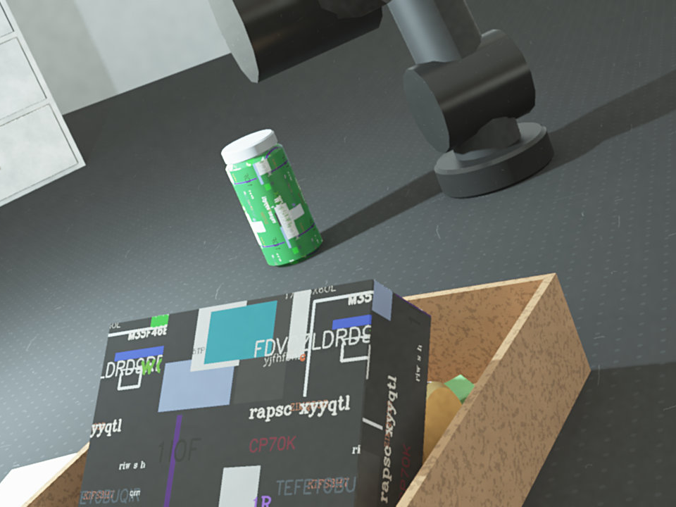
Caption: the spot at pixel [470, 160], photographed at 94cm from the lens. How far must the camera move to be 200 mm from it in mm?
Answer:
740 mm
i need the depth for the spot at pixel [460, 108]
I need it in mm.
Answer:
roughly 904 mm
